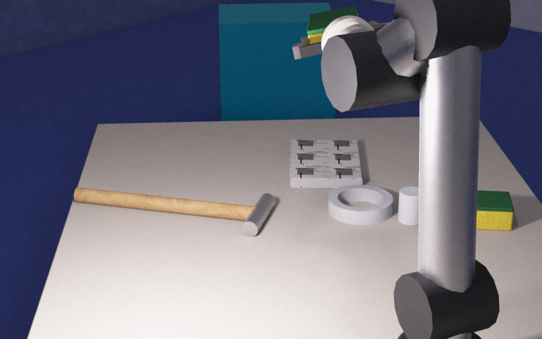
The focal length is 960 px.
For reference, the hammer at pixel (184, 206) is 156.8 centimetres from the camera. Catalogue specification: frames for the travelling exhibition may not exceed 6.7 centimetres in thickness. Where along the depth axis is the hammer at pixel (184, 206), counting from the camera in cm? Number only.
156.8
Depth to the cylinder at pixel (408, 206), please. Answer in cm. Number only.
152.7
